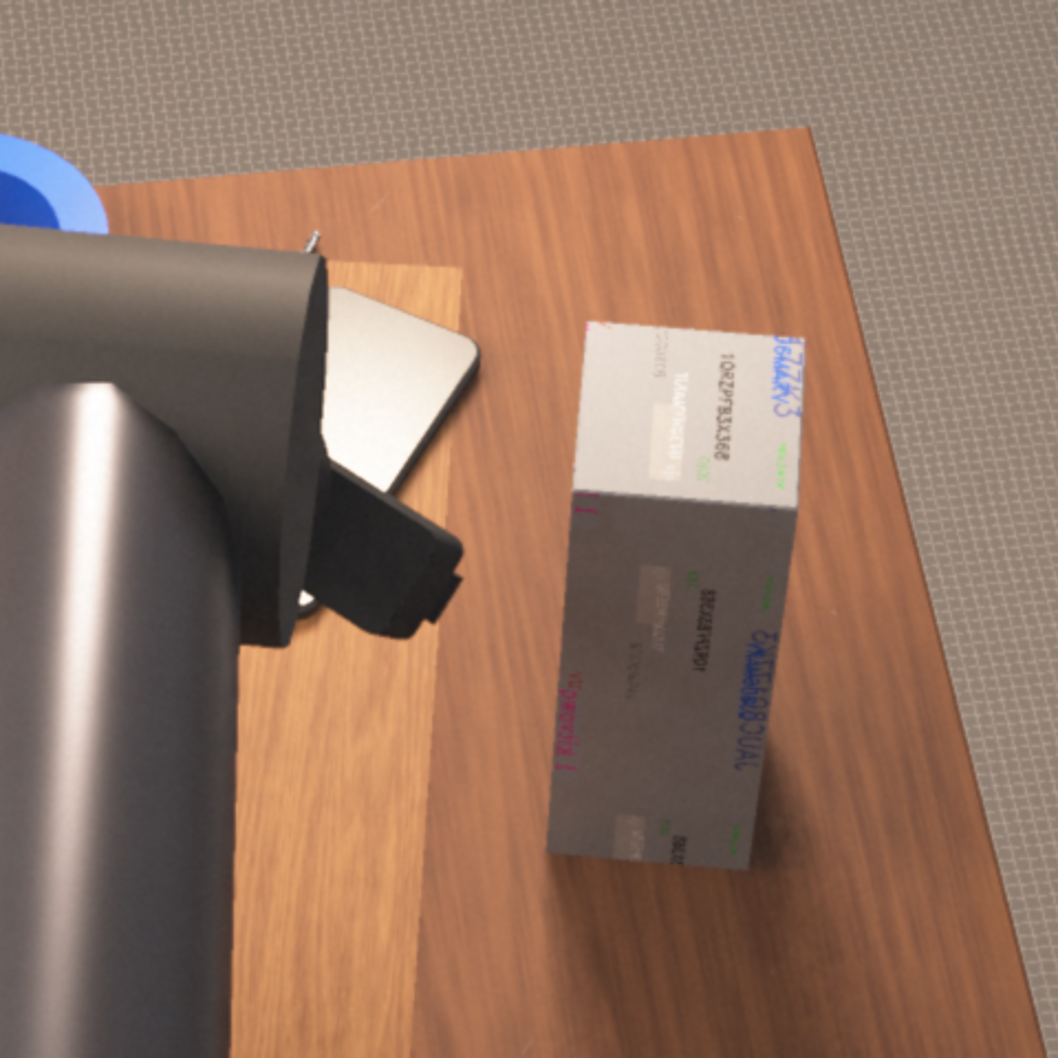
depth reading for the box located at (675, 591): 1.36m
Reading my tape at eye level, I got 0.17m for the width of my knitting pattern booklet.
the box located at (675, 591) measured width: 0.07m
